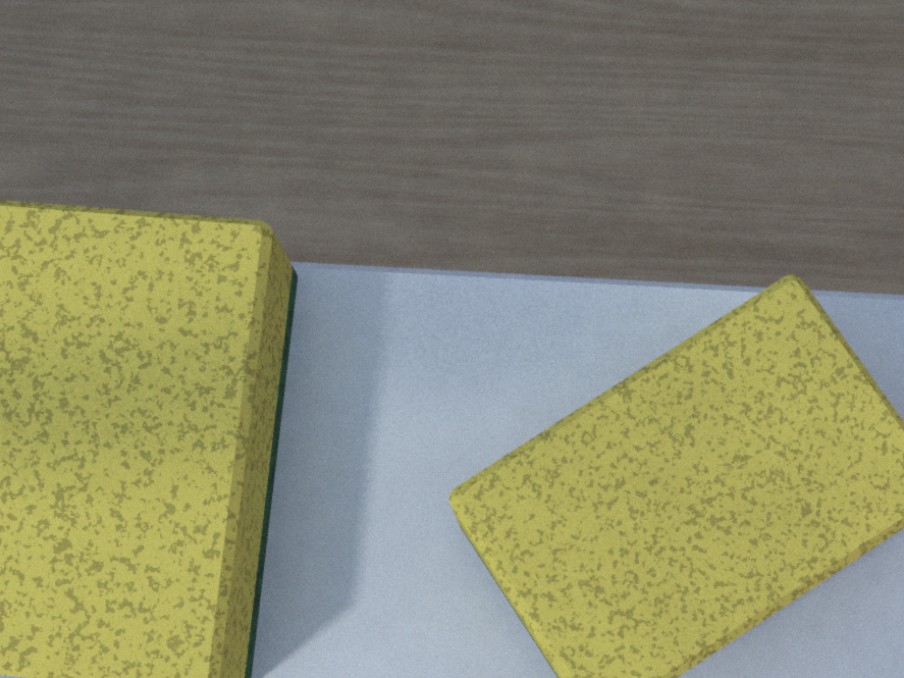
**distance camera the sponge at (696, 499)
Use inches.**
around 11in

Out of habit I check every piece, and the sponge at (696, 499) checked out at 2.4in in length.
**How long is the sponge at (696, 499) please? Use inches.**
2.4in

